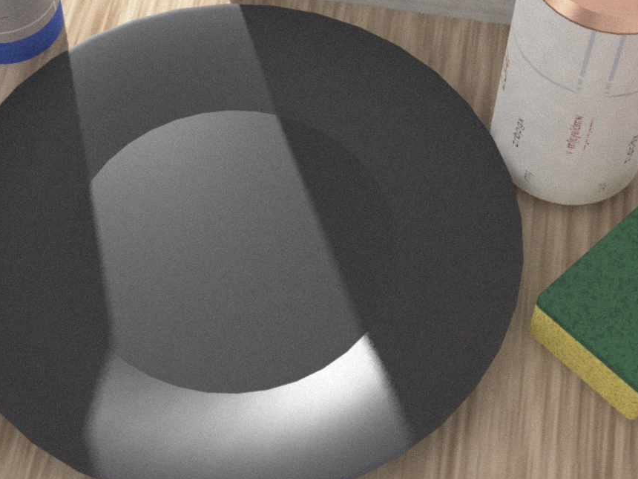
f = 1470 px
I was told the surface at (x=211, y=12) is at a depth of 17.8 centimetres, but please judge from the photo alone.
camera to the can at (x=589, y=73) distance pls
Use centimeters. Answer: 54.5
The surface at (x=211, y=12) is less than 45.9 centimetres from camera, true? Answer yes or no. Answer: no
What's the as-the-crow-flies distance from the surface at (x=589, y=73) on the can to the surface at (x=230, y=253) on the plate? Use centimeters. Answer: 16.4
